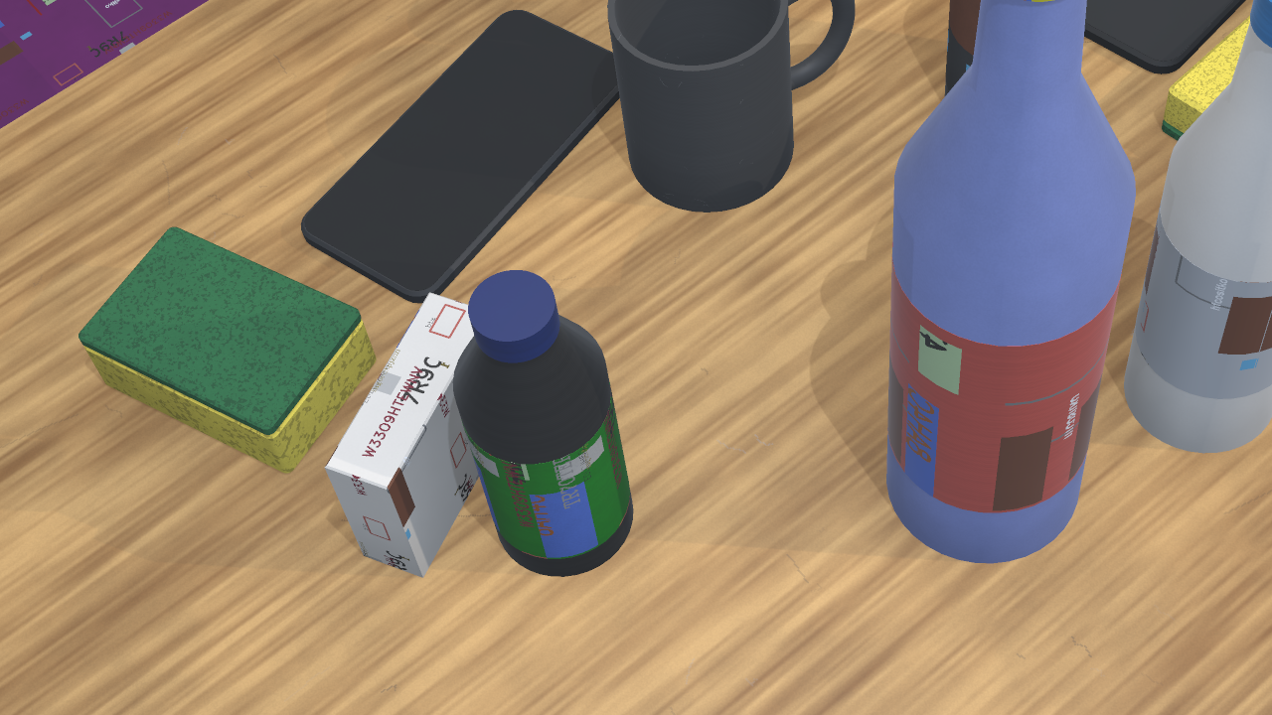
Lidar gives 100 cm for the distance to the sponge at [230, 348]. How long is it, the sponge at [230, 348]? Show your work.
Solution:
Depth ≈ 100.0 cm (given)
Edge pixels: (116, 289), (344, 402)
Size in the image = √((344 − 116)² + (402 − 289)²) = 254 px
Focal length ≈ 1940 px
Actual size = depth × size in the image ÷ focal length = 100.0 × 254 ÷ 1940 = 13.1 cm
